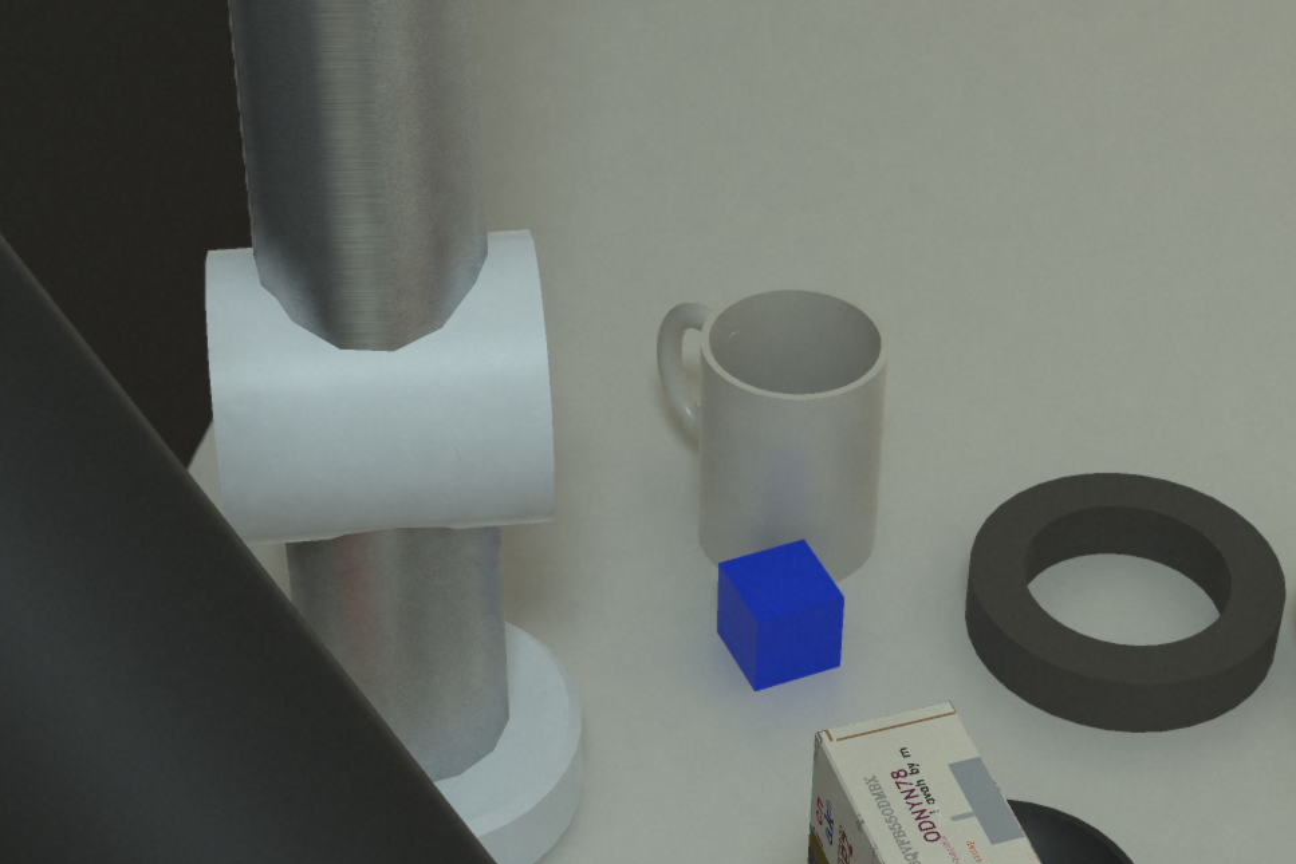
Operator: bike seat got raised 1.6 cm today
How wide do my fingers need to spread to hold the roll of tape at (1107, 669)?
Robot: 11.2 cm
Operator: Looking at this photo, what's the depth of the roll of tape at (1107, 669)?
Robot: 95.8 cm
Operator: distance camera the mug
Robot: 97.4 cm
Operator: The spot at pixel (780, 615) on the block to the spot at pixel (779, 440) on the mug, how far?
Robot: 6.3 cm
